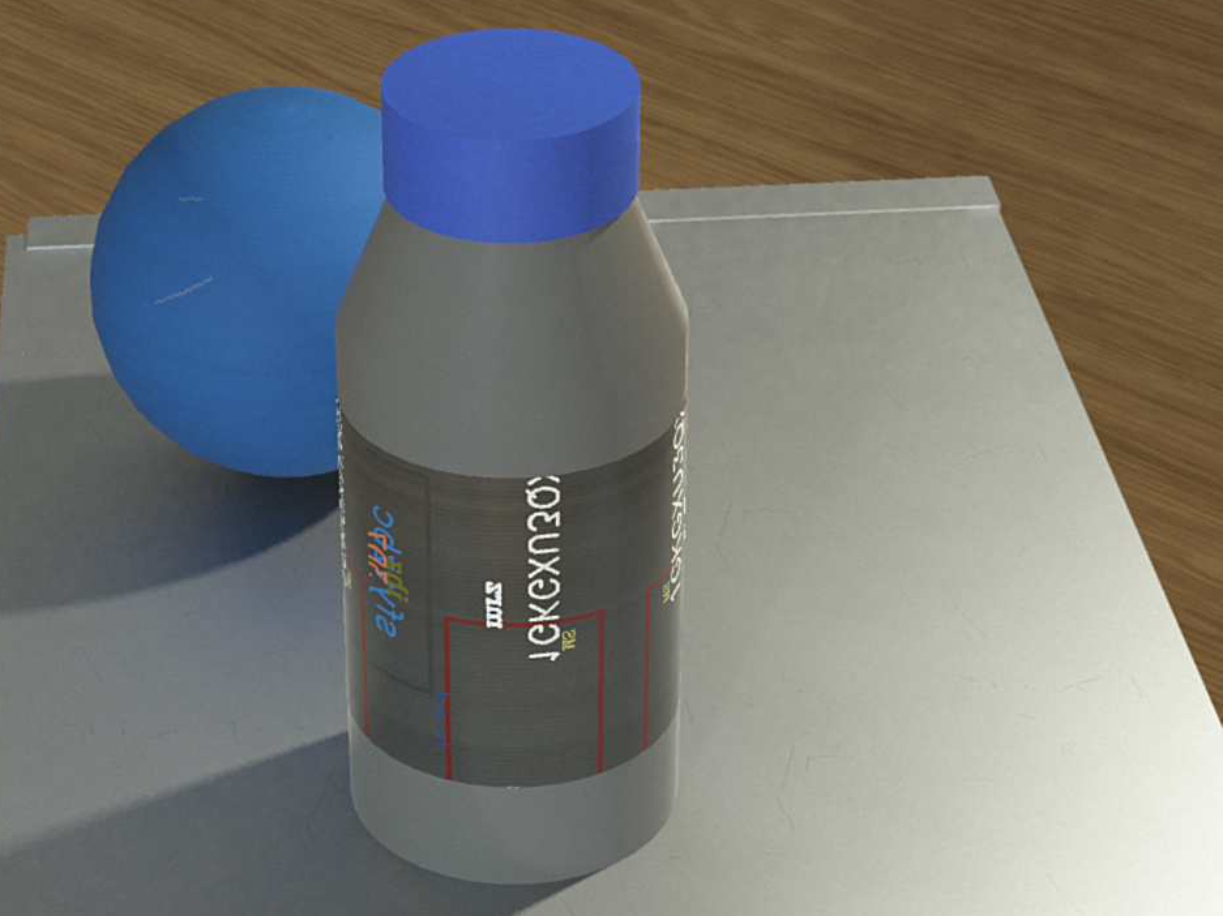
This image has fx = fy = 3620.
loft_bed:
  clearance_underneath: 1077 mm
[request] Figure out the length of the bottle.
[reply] 106 mm
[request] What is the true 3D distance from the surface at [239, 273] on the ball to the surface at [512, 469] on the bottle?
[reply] 91 mm
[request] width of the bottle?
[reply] 42 mm
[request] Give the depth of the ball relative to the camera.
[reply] 499 mm
